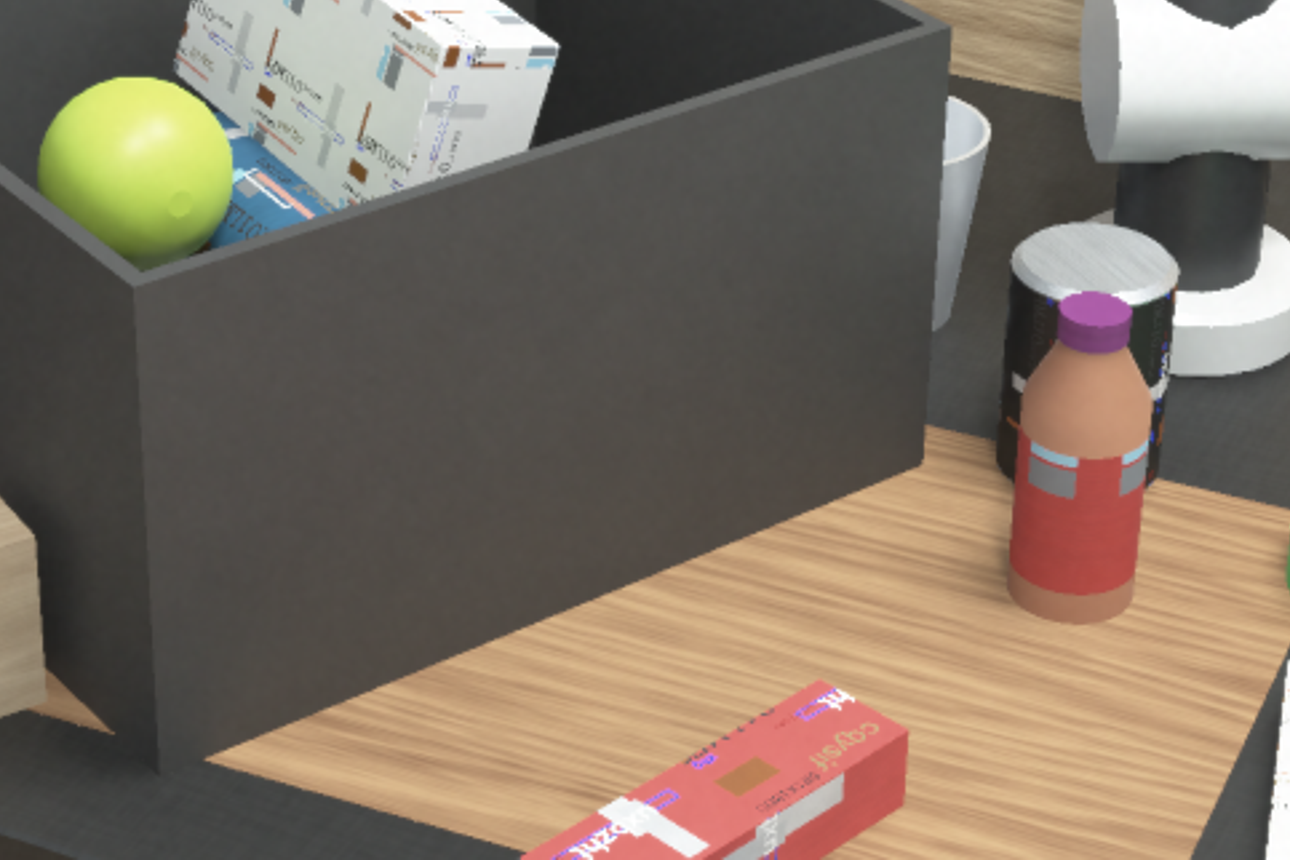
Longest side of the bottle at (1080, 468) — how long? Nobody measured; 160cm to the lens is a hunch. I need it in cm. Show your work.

Depth ≈ 147.5 cm
Edge pixels: (1067, 623), (1097, 291)
Span in the image = √((1097 - 1067)² + (623 - 291)²) = 333 px
Focal length ≈ 3510 px
Physical span = depth × span in the image / focal length = 147.5 × 333 / 3510 = 14.0 cm
